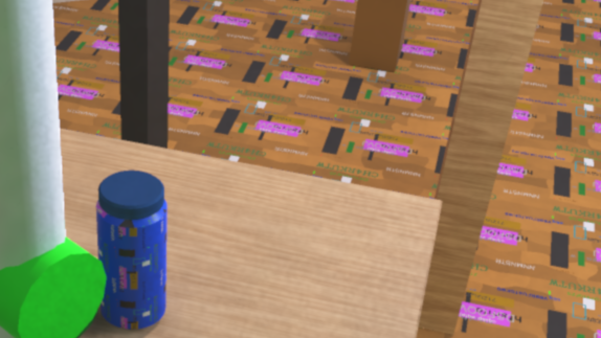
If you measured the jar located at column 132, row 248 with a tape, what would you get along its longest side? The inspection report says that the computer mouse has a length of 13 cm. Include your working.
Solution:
Depth ~ 89.1 cm
Edges: (131, 171), (131, 329)
Apparent span = 329 - 171 = 158 px
Focal length ~ 1000 px
Physical span = depth * apparent span / focal length = 89.1 * 158 / 1000 = 14.1 cm
